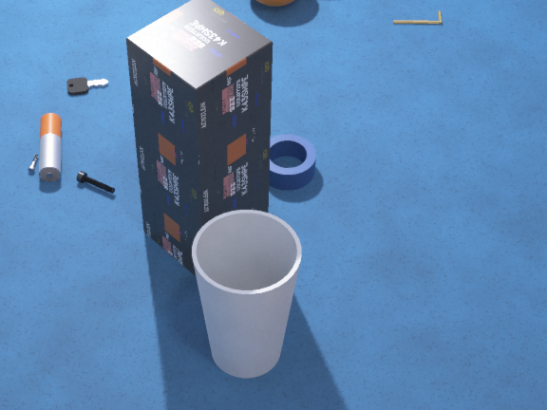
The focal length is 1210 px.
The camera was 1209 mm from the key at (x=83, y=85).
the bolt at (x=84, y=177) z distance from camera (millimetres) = 1120
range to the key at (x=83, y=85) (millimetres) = 1209
